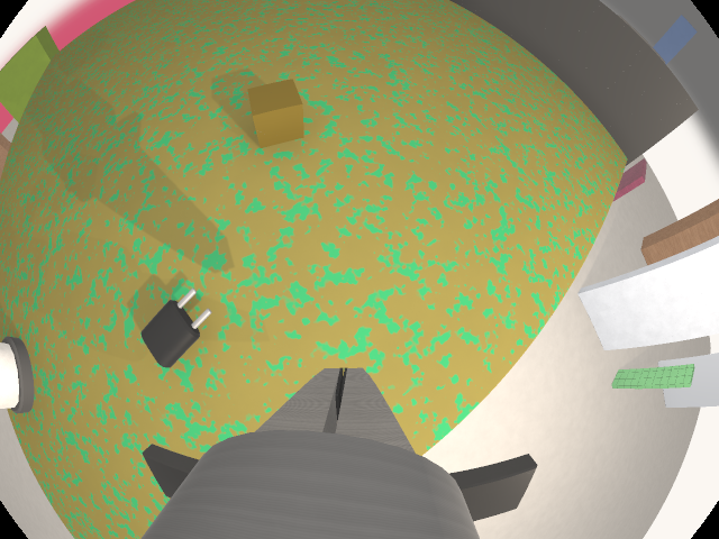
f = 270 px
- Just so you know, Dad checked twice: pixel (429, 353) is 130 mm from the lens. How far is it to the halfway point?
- 65 mm
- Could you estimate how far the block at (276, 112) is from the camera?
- ~127 mm
